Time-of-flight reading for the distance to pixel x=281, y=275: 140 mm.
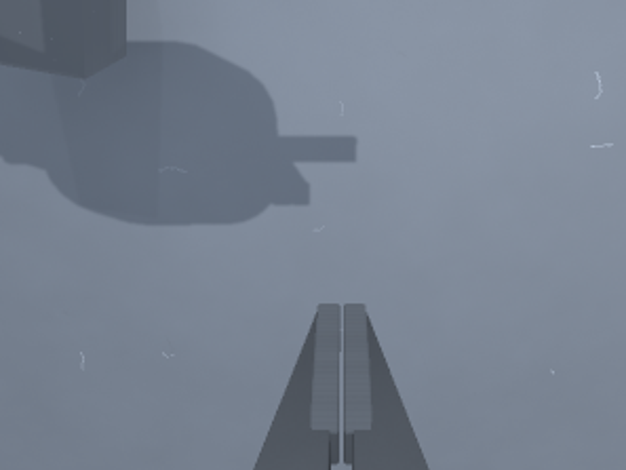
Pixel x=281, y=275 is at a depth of 140 mm.
